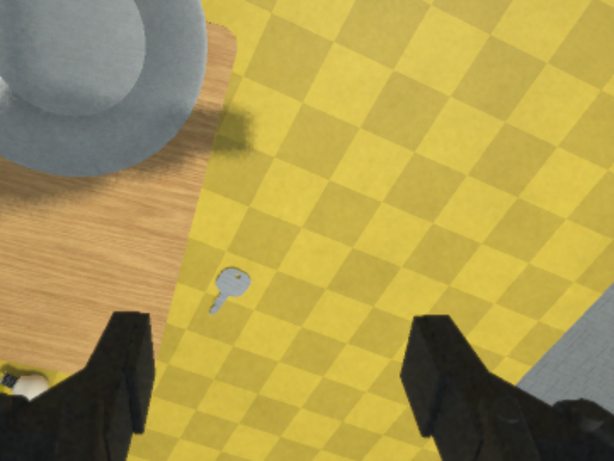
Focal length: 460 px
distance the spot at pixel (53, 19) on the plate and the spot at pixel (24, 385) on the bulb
About 281mm.
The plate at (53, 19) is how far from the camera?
About 224mm.
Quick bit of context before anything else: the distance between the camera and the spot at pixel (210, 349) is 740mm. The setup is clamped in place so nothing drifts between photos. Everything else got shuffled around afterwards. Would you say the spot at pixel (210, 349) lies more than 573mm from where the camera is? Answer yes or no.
yes
